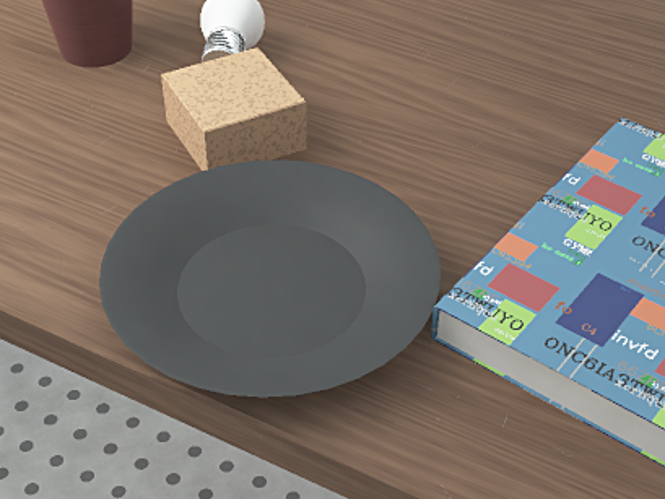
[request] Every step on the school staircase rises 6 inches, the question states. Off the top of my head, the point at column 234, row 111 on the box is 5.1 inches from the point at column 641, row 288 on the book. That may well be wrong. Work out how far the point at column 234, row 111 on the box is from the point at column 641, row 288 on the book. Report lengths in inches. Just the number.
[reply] 9.9
